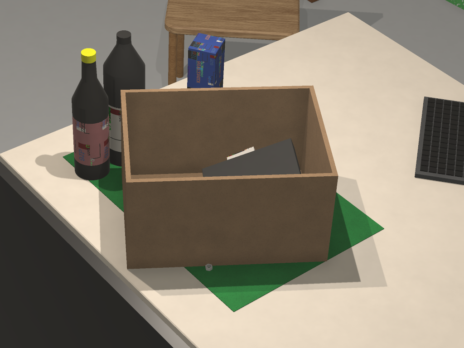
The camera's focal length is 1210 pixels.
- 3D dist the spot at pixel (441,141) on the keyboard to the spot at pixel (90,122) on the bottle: 0.8 m
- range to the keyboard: 2.73 m
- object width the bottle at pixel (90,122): 0.07 m
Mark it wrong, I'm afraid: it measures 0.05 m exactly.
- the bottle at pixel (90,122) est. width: 0.05 m
